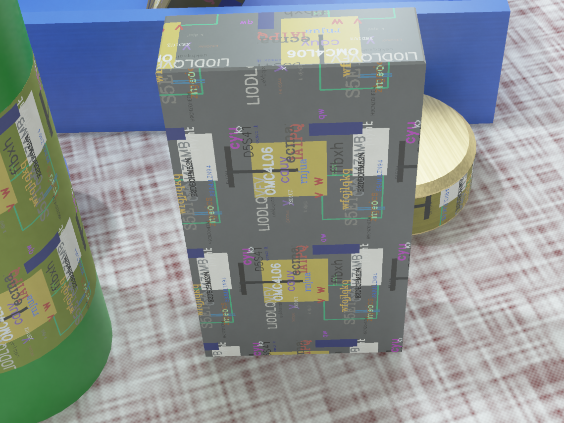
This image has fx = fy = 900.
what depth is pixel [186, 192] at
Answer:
about 33.6 cm
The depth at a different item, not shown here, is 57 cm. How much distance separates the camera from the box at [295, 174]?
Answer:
about 32.9 cm
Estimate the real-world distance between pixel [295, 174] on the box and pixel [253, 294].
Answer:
about 7.1 cm
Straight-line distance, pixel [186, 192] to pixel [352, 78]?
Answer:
about 8 cm
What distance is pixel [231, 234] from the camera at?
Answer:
about 35.2 cm
